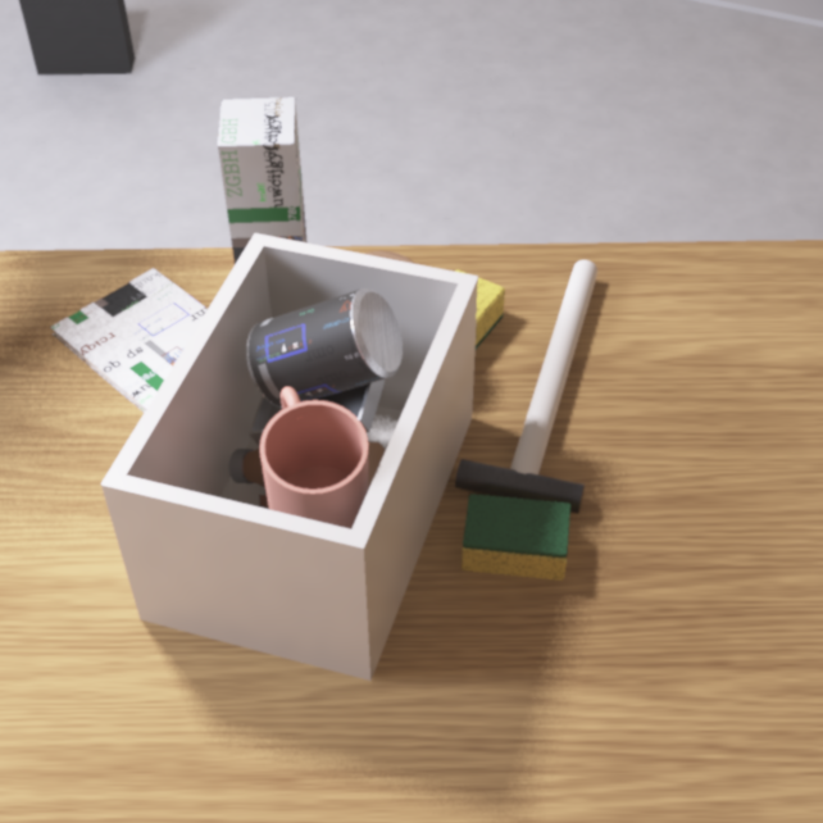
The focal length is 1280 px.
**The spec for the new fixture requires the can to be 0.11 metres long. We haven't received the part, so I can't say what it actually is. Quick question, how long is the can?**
Probably 0.125 metres.

